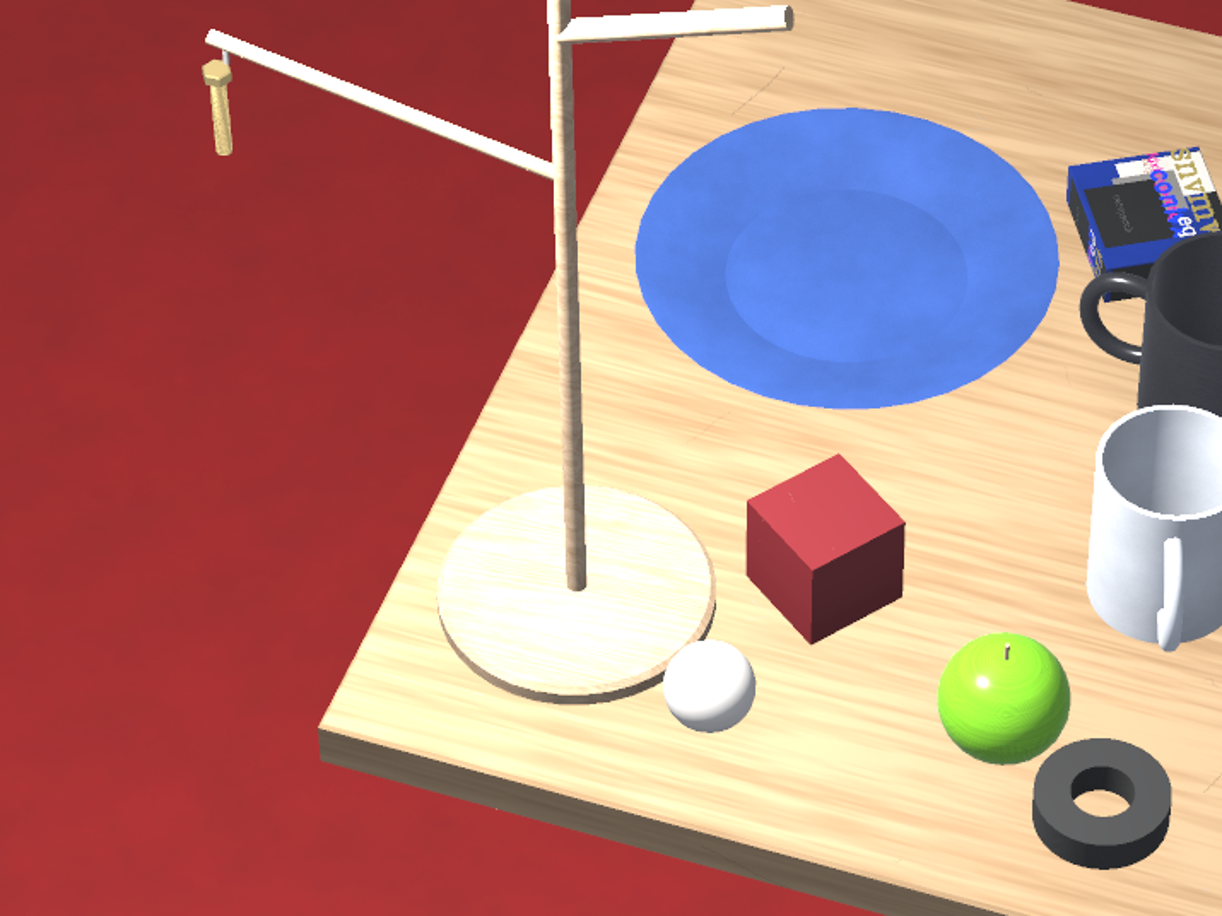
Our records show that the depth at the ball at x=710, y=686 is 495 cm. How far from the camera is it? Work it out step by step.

Depth ≈ 495.0 cm, as given
Answer: 495.0 cm
